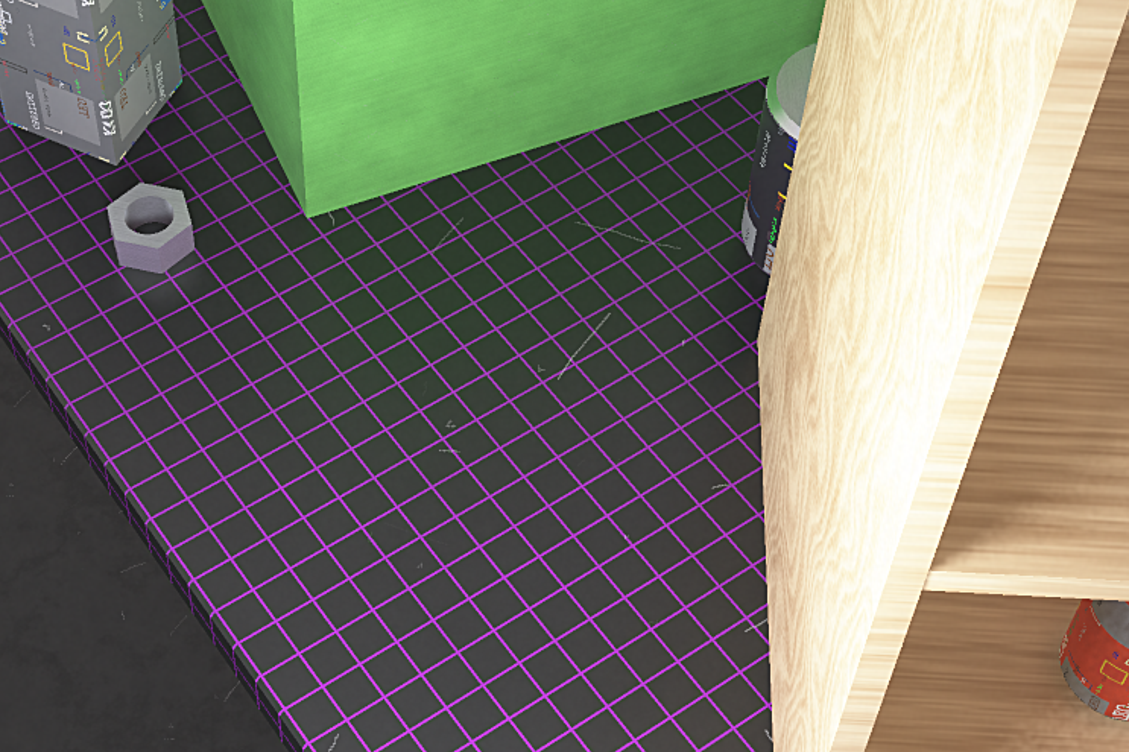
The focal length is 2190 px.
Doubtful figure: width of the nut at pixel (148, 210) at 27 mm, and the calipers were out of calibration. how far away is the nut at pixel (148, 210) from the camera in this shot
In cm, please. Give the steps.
Actual size ≈ 3.9 cm
Endpoints: (112, 237), (189, 218)
Apparent size = sqrt((189 - 112)^2 + (237 - 218)^2) = 79 px
Distance = focal length * actual size / apparent size = 2190 * 3.9 / 79 = 108.1 cm
